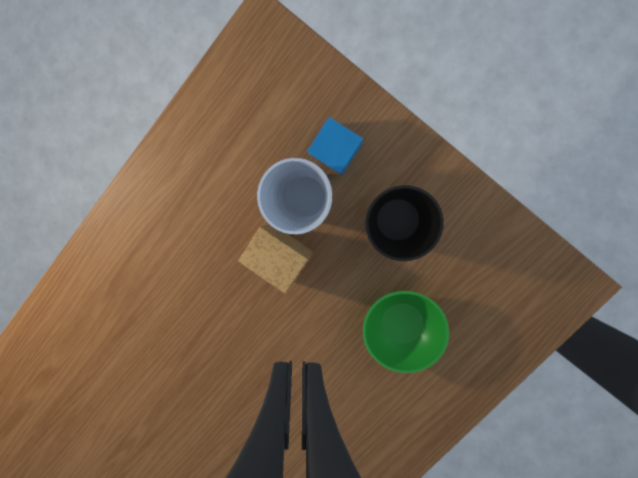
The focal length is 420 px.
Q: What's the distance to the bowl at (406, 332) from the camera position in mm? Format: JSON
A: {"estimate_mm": 517}
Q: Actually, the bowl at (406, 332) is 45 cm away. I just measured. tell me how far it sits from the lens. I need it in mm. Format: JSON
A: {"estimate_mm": 450}
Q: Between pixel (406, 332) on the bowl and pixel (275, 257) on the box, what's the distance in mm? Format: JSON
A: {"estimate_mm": 165}
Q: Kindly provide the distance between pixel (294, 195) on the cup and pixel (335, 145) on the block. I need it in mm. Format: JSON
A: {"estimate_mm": 75}
